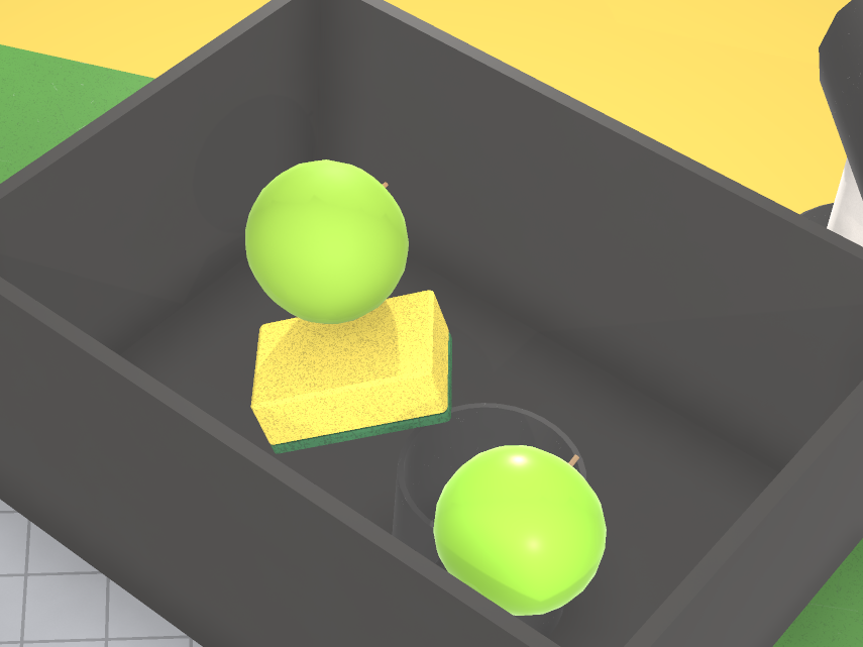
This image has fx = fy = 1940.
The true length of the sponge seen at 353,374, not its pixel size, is 4 inches.
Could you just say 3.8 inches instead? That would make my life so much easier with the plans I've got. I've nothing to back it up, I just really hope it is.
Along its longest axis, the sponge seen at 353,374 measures 4 inches.
